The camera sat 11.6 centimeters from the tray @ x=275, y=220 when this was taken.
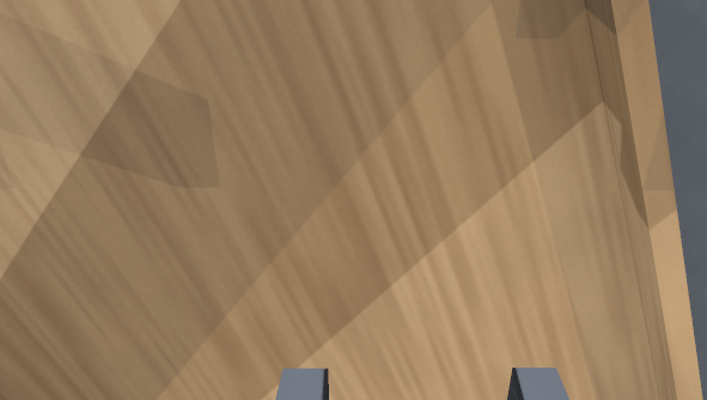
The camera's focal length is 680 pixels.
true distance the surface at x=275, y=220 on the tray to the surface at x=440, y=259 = 3 centimeters
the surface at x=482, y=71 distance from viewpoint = 10.2 centimeters
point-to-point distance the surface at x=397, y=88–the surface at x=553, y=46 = 2.4 centimeters
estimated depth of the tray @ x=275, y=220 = 11.6 centimeters
